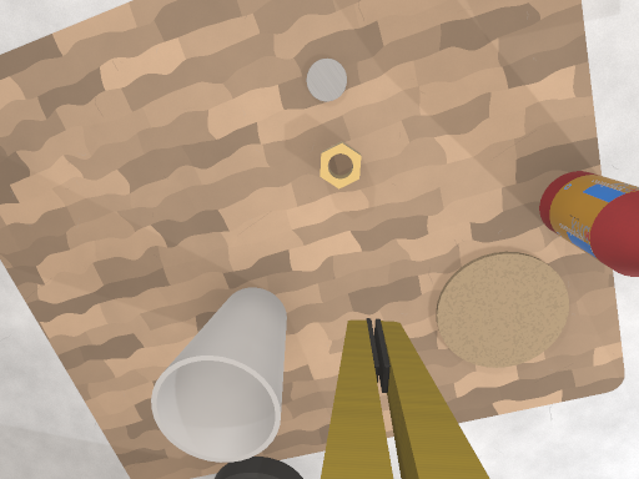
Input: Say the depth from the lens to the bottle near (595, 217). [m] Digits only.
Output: 0.22
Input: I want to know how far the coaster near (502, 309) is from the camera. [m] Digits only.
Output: 0.303
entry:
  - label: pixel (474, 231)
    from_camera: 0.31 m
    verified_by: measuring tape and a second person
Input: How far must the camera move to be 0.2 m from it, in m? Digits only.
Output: 0.11
